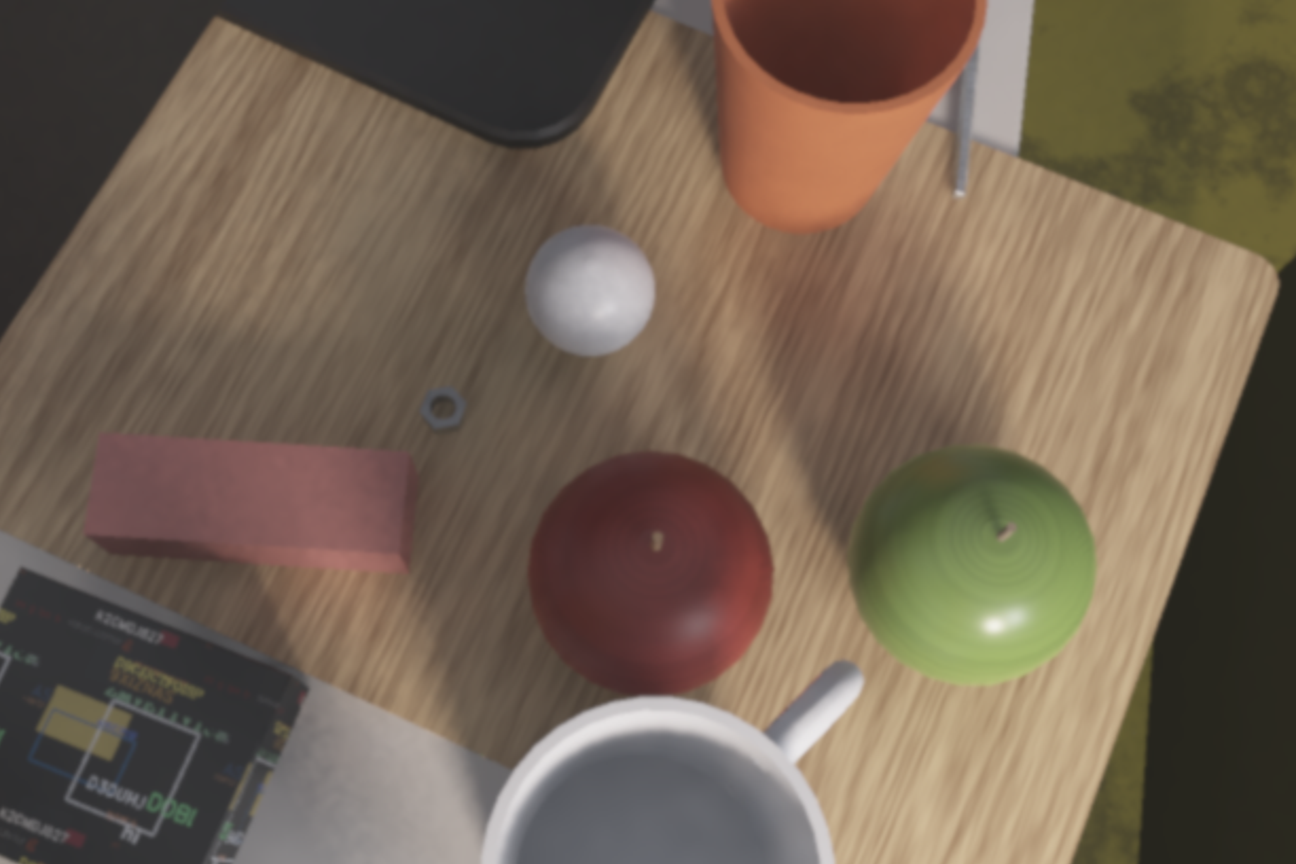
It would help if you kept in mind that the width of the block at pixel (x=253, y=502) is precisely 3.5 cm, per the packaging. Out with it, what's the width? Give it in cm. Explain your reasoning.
Physical size = 3.5 cm, as given
No estimate is needed, so the answer is 3.5 cm.
